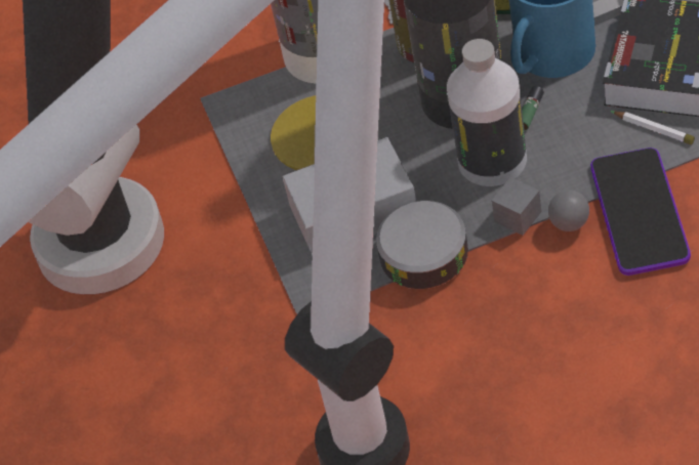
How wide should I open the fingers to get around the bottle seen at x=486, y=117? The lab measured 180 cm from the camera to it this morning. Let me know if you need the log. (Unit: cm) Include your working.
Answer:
Distance ≈ 180.0 cm, as given
Opposite edges: (451, 116), (521, 108)
Size in the image = √((521 − 451)² + (116 − 108)²) = 70 px
Focal length ≈ 1870 px
Real size = distance × size in the image / focal length = 180.0 × 70 / 1870 = 6.7 cm
